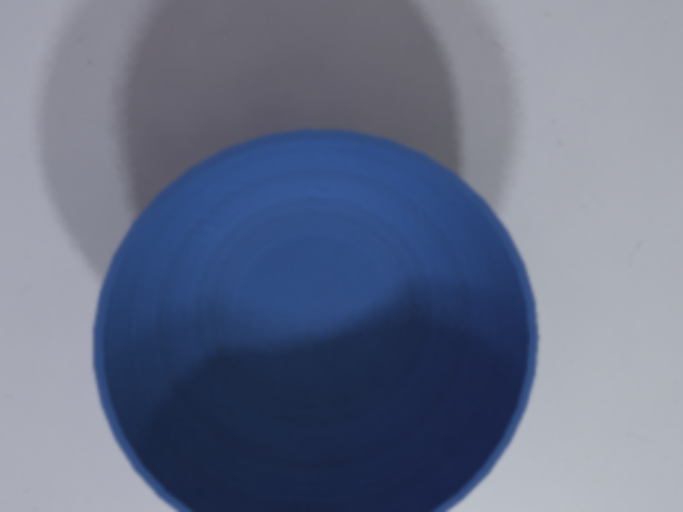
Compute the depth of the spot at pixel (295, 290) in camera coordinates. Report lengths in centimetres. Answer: About 28.3 cm
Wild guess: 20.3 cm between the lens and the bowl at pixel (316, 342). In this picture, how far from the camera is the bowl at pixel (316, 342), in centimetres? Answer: About 28.8 cm
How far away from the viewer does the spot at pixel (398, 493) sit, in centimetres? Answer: About 27 cm
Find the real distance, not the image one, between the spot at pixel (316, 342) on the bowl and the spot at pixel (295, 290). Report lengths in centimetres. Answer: About 2.1 cm
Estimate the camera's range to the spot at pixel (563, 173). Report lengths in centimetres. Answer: About 28.4 cm
